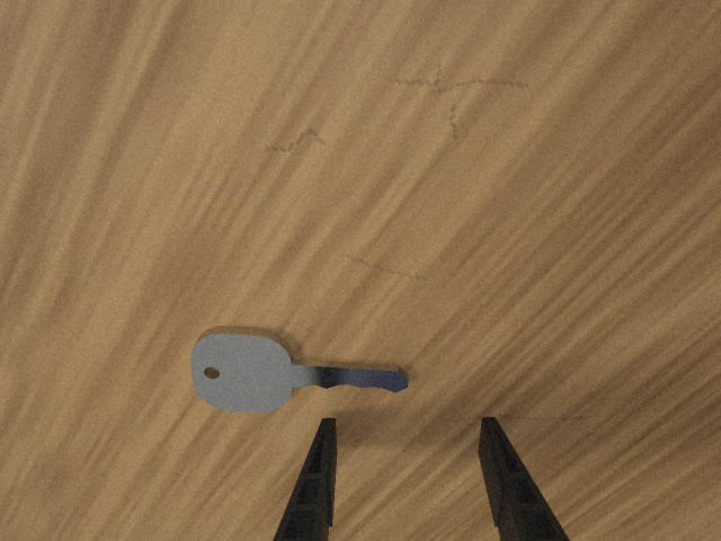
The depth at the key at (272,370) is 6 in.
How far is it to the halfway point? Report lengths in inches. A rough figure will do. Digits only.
3
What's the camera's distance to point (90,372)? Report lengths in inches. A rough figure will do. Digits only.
6
